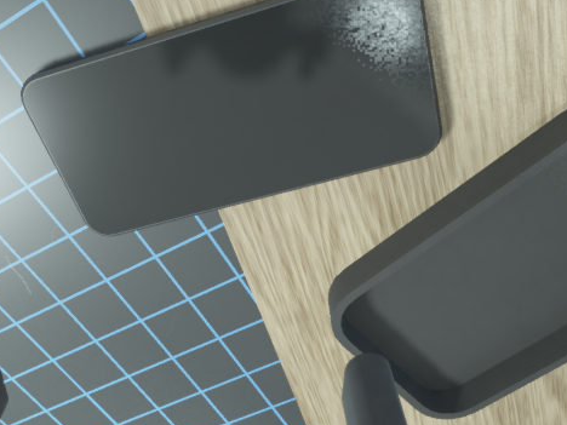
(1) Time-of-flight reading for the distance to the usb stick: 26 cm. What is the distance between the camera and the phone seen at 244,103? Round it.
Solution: 22 cm
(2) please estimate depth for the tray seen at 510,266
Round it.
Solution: 26 cm
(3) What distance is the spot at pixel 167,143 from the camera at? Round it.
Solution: 22 cm
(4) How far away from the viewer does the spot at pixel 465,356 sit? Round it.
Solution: 29 cm
